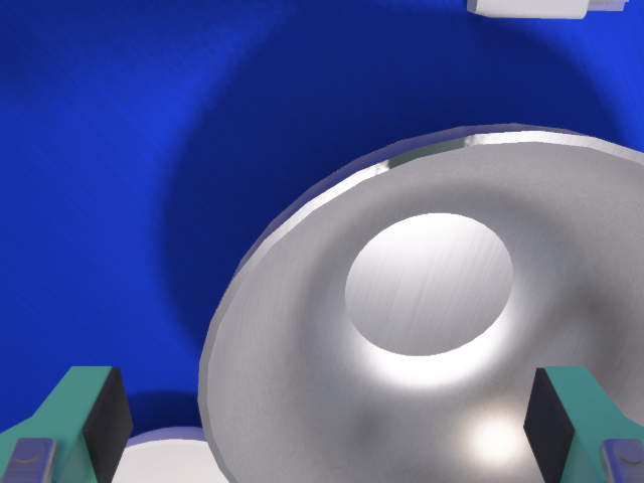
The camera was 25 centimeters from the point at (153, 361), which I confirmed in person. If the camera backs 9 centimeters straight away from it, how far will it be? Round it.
34 centimeters.
